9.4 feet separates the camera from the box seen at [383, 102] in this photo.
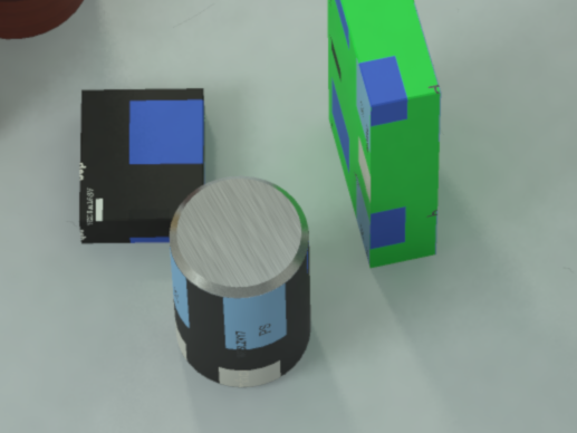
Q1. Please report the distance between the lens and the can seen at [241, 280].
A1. 9.5 feet.

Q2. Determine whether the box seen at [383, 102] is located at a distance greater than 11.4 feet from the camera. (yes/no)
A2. no

